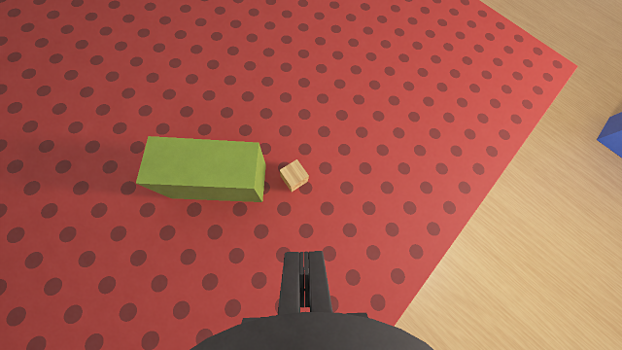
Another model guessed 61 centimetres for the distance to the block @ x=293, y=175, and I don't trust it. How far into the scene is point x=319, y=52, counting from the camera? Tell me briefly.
Estimated at 41.6 centimetres.

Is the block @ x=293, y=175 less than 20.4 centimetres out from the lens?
No.

